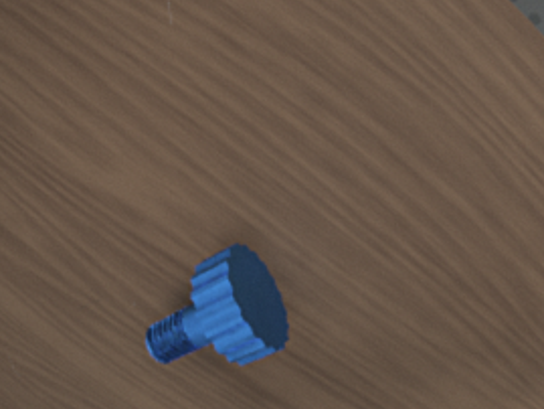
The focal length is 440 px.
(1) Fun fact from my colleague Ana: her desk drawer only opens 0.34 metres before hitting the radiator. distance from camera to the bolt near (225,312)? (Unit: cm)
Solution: 12.7cm
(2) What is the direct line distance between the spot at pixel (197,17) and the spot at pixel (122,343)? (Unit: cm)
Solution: 13.5cm
